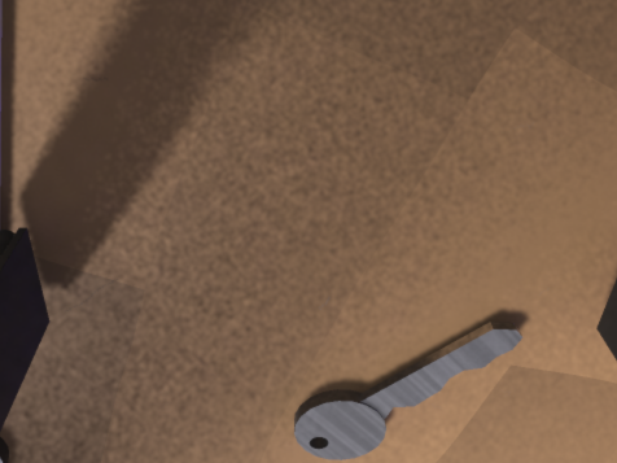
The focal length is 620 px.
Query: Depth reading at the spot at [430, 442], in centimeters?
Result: 13.6
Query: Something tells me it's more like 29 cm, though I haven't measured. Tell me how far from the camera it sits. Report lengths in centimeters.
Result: 13.6
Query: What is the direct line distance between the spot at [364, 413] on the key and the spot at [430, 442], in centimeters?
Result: 2.1
